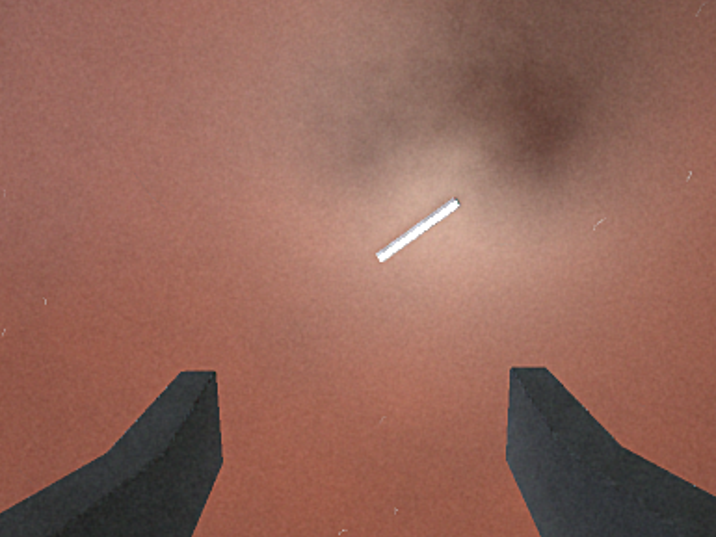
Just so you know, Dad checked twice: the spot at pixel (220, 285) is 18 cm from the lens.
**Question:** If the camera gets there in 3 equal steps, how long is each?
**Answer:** It works out to 6 cm.

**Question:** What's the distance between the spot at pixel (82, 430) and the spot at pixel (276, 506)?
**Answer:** It comes to 8.1 cm.

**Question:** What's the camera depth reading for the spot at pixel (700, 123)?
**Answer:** 13.7 cm from the camera.

